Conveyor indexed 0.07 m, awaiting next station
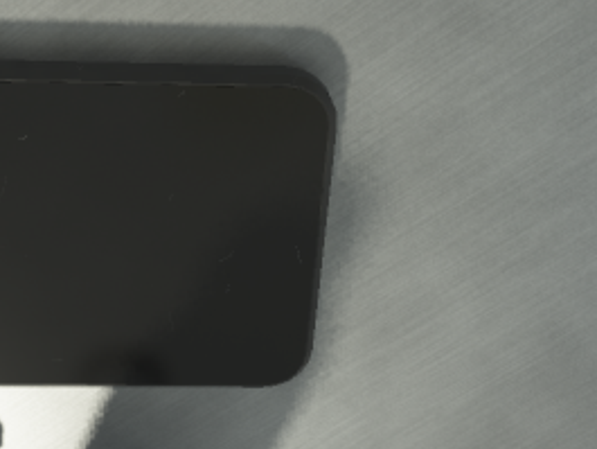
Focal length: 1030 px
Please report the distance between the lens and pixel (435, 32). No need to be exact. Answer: 0.2 m.
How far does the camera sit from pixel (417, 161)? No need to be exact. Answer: 0.22 m.
